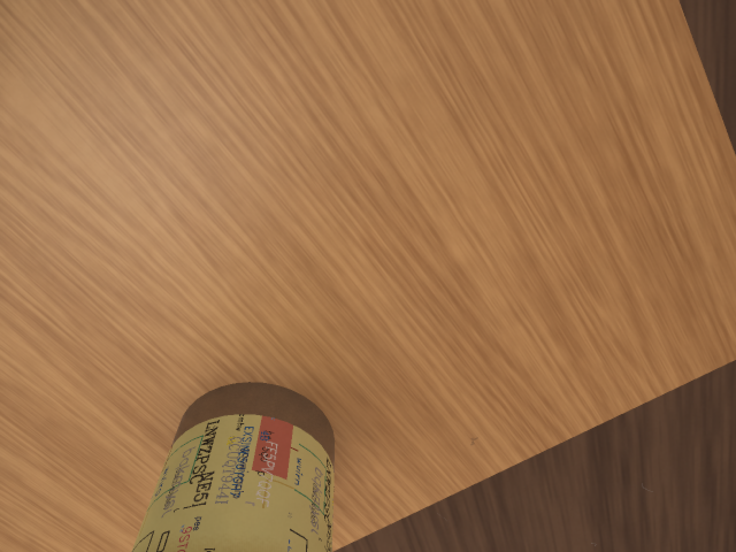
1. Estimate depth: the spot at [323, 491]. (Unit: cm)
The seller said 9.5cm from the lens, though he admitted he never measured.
~16.2cm
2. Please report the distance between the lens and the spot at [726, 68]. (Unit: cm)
~13.8cm
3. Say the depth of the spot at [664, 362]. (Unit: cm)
~18.1cm
